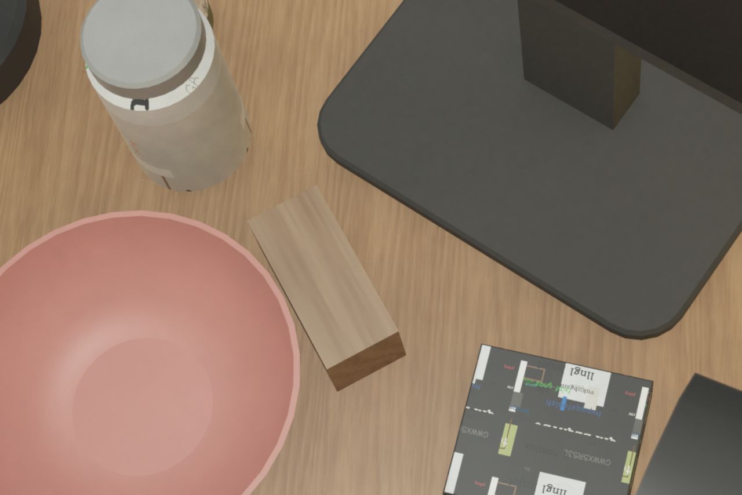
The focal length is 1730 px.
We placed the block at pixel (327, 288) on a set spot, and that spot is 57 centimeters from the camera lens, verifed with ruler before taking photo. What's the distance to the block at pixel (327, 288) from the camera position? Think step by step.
Depth = 57.0 cm (as stated)
So the depth is 57.0 cm.
